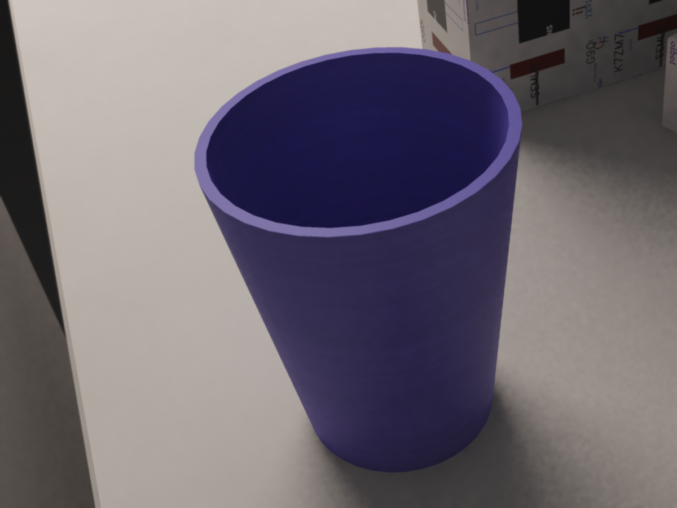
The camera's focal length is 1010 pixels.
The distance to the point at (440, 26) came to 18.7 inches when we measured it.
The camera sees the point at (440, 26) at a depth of 18.7 inches.
